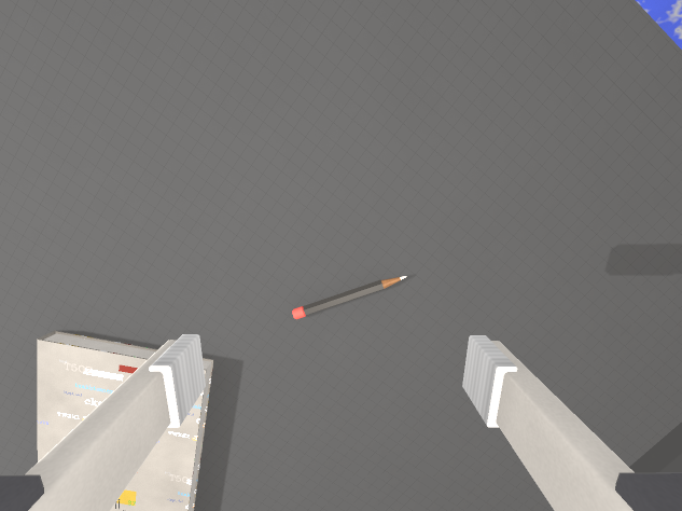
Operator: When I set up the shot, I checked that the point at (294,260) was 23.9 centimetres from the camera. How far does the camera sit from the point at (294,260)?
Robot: 23.9 centimetres
